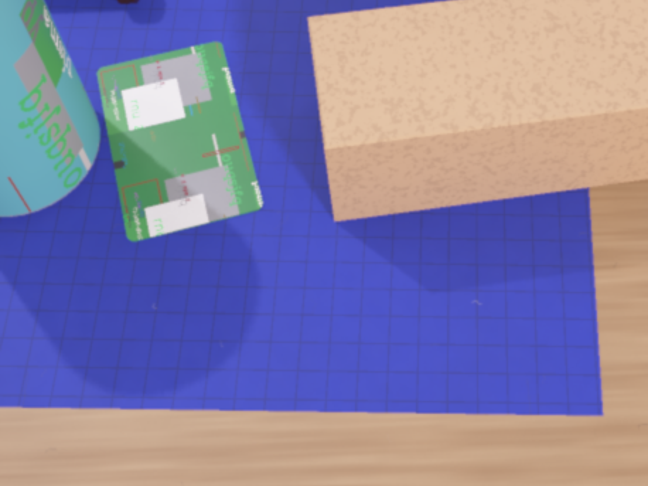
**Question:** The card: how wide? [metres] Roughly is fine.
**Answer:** 0.05

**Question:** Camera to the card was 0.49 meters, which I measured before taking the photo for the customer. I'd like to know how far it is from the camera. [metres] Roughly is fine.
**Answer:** 0.49

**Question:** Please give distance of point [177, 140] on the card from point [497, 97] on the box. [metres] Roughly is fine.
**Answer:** 0.15

